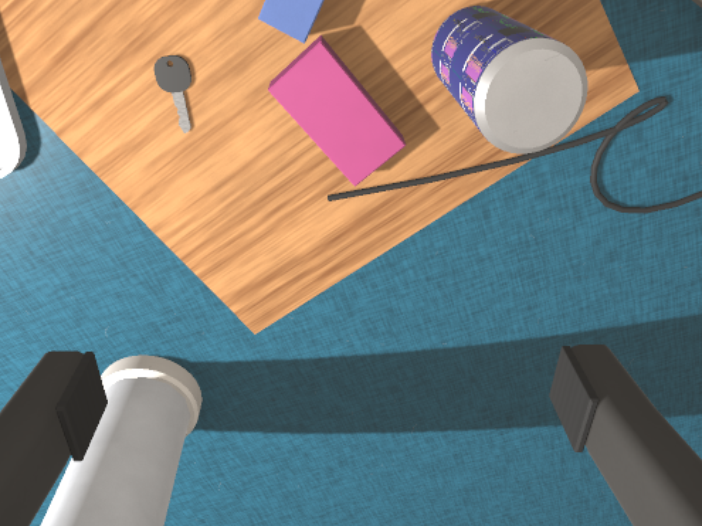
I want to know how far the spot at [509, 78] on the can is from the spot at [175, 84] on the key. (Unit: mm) Around 225 mm
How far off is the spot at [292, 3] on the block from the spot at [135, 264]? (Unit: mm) Around 230 mm
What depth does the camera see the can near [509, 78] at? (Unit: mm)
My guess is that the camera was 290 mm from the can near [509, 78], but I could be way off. Around 273 mm
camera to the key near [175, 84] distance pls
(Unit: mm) Around 395 mm
